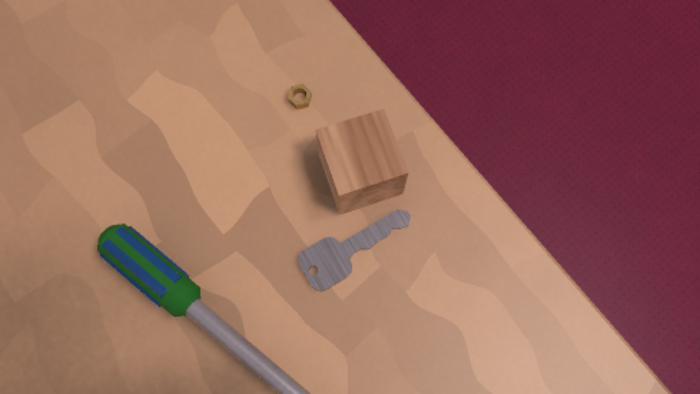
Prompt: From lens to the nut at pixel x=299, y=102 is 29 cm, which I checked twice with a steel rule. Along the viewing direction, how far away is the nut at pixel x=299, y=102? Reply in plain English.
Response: The z-distance from the camera to the nut at pixel x=299, y=102 is 29 cm.

